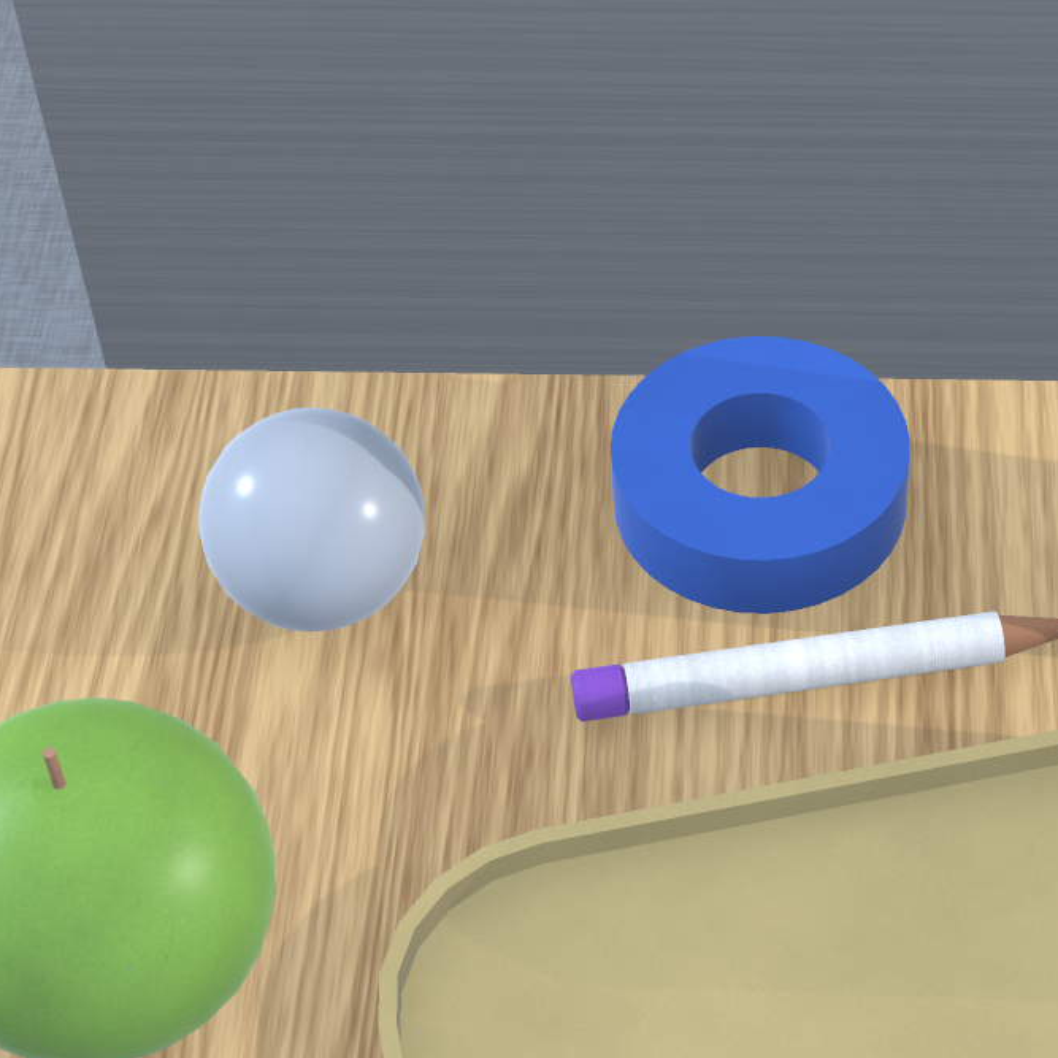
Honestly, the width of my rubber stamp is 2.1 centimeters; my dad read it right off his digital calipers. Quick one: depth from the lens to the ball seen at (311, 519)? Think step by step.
Actual size ~ 4.8 cm
Opposite edges: (200, 519), (424, 519)
Size in pixels = 424 - 200 = 224 px
Focal length ~ 2880 px
Distance from the camera = focal length * actual size / size in pixels = 2880 * 4.8 / 224 = 61.7 cm
